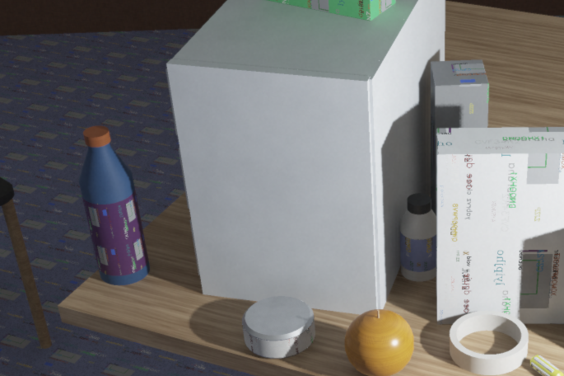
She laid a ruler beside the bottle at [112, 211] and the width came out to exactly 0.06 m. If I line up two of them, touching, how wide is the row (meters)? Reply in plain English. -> That comes to 0.12 m.
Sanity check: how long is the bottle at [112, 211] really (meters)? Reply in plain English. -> The longest visible dimension of the bottle at [112, 211] is 0.2 m.
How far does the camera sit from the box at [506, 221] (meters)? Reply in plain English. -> Seen from the camera, the box at [506, 221] lies at a depth of 1.2 m.
